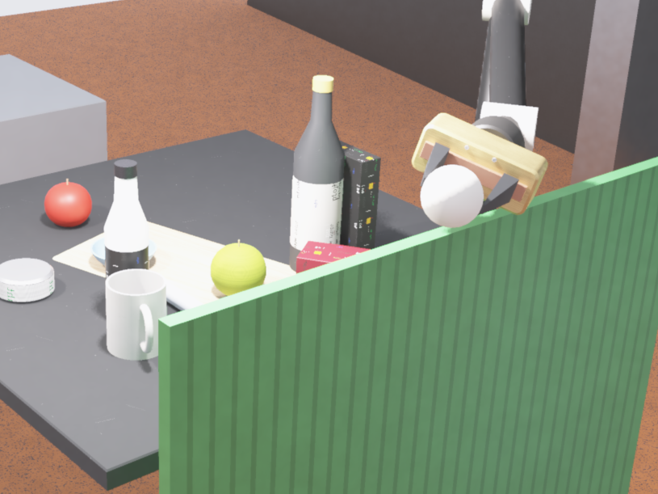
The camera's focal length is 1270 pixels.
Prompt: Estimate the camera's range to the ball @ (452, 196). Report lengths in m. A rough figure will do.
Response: 1.3

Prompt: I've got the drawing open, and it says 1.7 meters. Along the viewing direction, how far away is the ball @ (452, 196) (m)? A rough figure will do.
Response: 1.7

